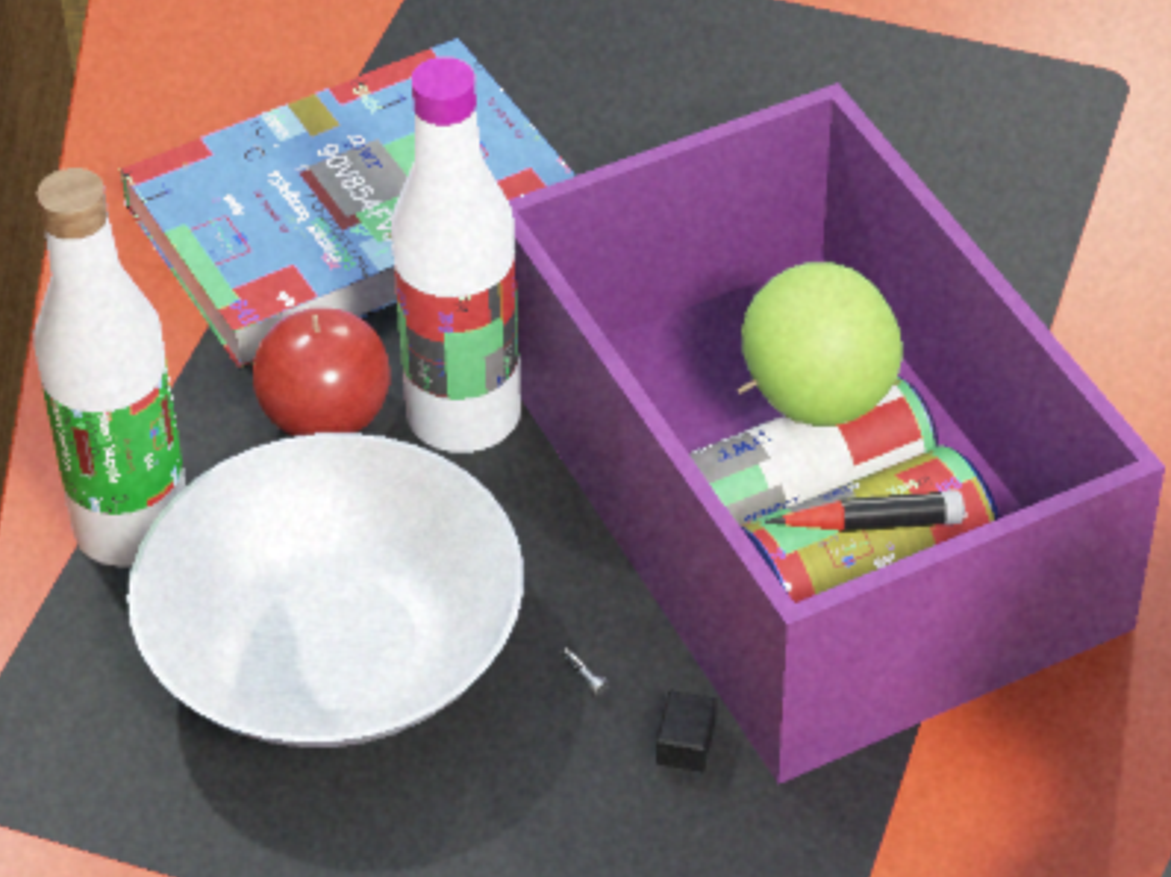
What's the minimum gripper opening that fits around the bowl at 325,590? 0.19 metres.
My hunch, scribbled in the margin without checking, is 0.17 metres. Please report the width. 0.19 metres.
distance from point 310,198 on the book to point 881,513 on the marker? 0.4 metres.
